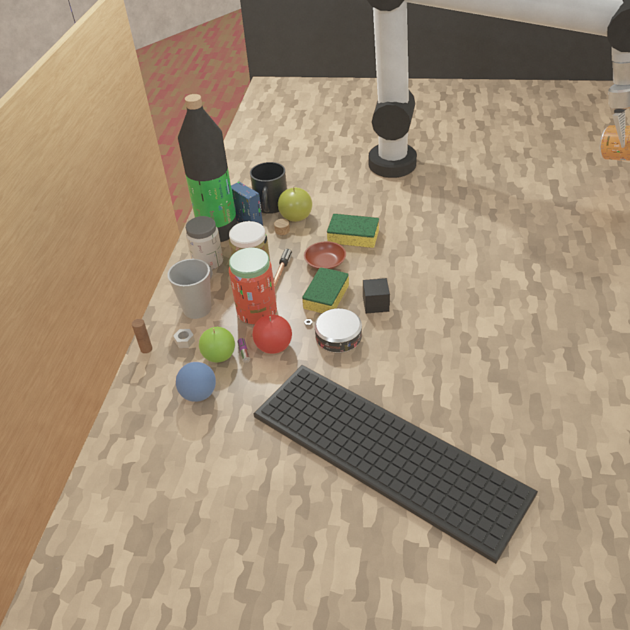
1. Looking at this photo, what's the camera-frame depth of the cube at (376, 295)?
I'd estimate 1262 millimeters.
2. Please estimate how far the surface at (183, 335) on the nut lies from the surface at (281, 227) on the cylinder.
Straight line: 348 millimeters.
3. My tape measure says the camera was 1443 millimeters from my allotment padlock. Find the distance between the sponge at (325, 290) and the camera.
Close to 1298 millimeters.
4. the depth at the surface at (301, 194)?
1473 millimeters.
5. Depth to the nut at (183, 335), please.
1268 millimeters from the camera.
